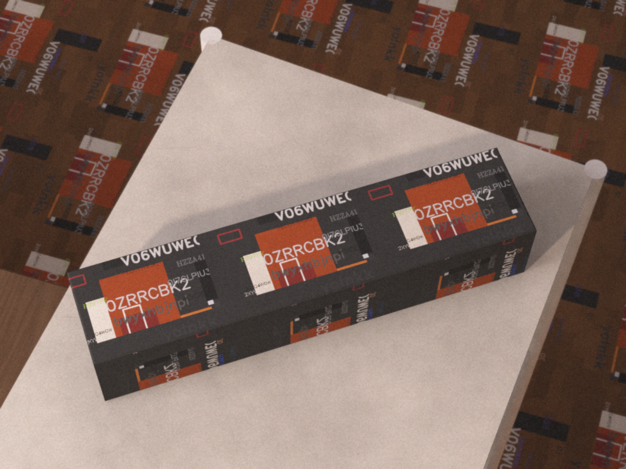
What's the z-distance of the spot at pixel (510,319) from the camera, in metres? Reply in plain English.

I'd estimate 0.623 meters.

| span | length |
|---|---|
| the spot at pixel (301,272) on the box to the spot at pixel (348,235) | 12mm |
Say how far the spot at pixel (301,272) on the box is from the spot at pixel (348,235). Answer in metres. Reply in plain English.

Straight line: 0.012 meters.

